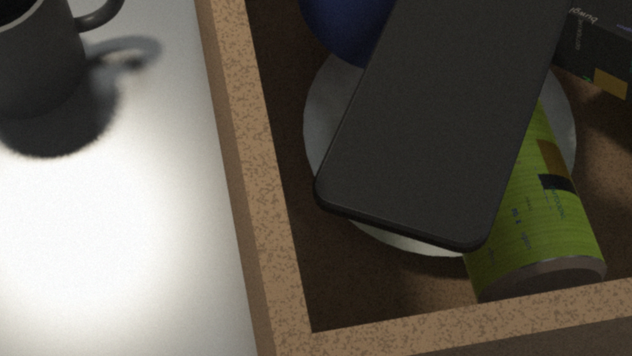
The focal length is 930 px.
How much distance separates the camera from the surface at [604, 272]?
48 cm
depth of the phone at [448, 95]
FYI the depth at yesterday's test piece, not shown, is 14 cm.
40 cm
